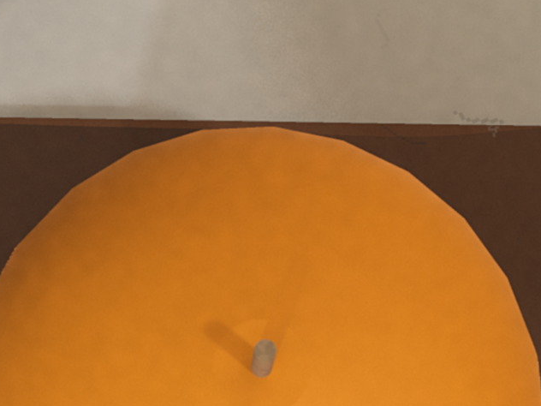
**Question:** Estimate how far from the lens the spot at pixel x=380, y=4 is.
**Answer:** I'd say 293 mm.

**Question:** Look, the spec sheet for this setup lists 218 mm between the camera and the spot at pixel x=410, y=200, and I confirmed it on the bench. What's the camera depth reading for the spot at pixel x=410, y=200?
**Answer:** 218 mm, going by the figure you gave.

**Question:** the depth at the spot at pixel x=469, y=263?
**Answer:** 216 mm.

